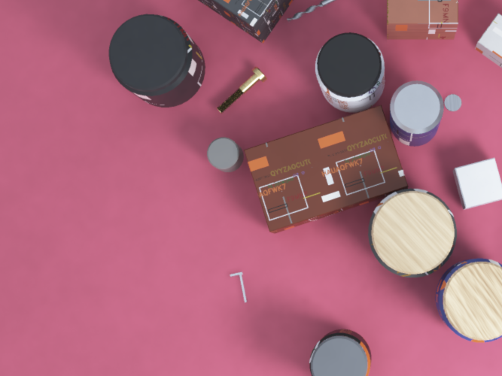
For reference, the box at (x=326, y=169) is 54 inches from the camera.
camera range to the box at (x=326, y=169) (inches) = 54
